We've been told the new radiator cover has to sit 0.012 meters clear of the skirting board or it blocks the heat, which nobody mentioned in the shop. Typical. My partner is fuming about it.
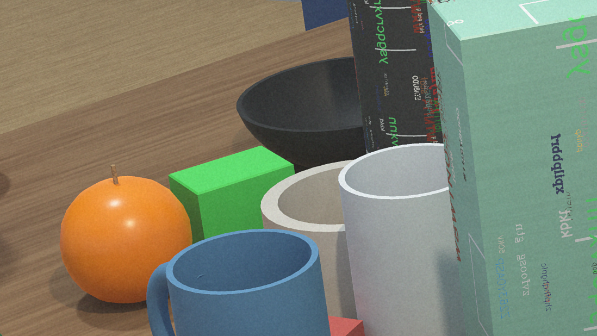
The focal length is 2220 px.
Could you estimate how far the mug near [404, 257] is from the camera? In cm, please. 102 centimeters
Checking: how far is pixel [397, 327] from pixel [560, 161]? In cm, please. 19.2 centimeters
